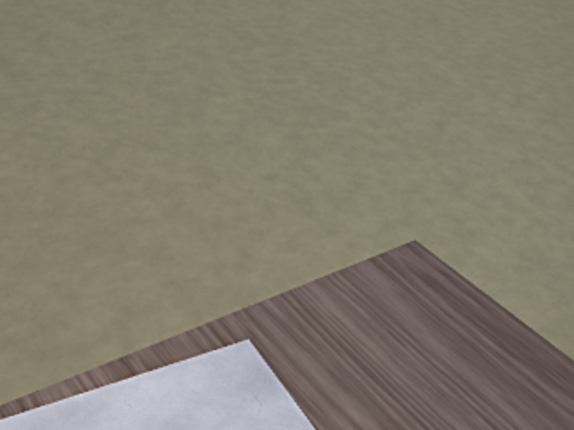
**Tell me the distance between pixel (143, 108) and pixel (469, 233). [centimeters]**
roughly 123.4 cm

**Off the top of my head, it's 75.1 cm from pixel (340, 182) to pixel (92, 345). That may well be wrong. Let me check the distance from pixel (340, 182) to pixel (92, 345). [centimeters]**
roughly 106 cm

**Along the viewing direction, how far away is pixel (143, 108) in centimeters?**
roughly 253 cm

